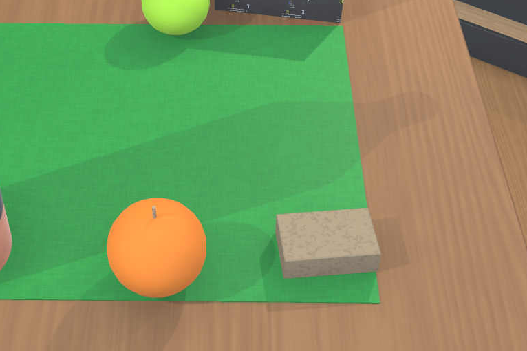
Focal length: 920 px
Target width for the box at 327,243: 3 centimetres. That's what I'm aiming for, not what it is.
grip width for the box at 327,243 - 5 centimetres
